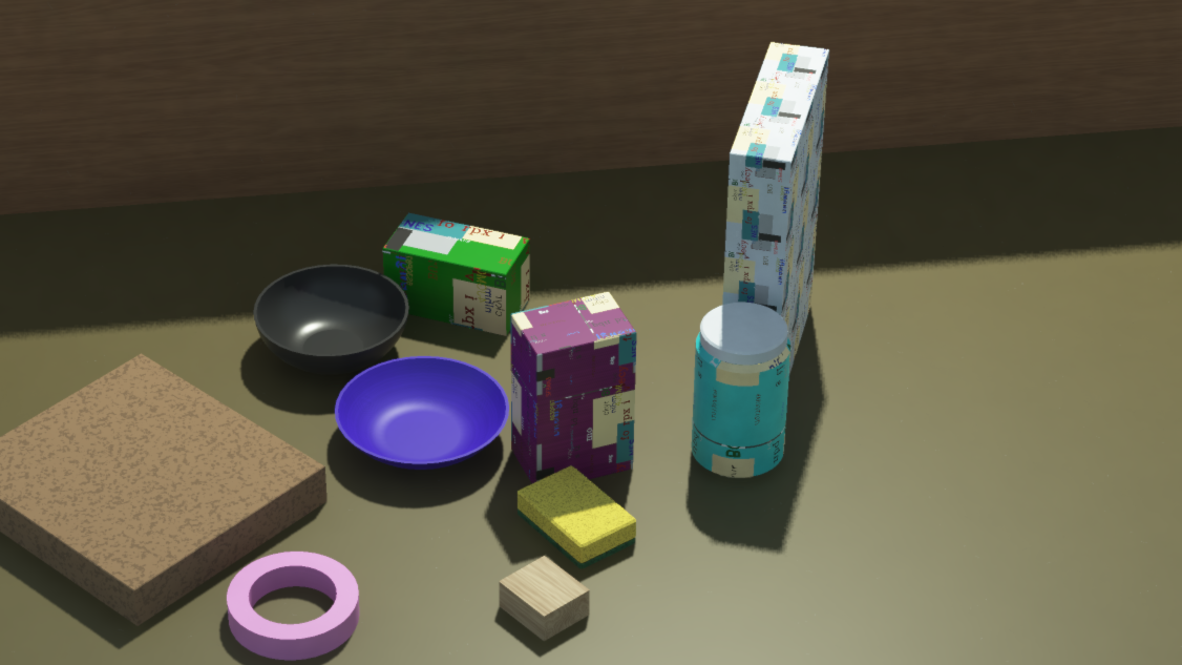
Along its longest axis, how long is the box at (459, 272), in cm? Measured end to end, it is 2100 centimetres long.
2100 centimetres can't be right. It looks like about 14 centimetres.
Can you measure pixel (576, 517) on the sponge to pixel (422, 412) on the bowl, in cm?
23 centimetres
